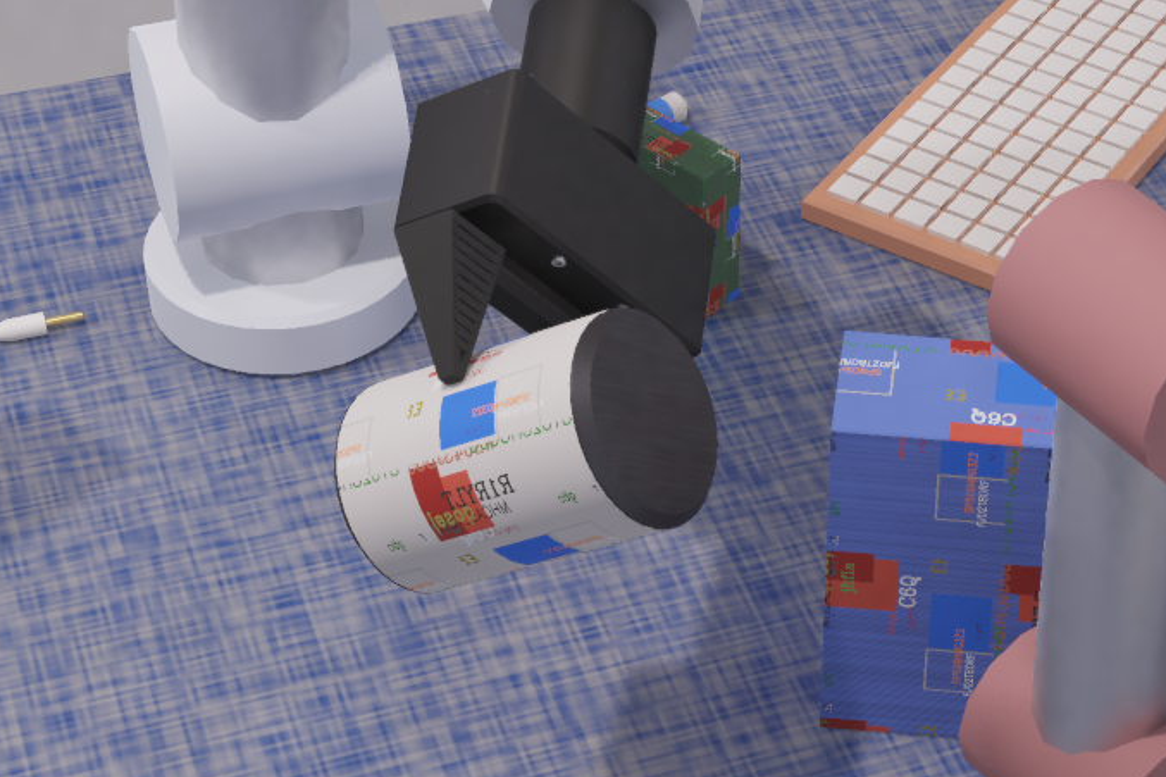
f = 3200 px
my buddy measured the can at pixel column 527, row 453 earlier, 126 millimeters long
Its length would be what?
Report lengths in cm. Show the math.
Actual size: about 12.6 cm (your figure)
There's nothing to calculate: the length is 12.6 cm.
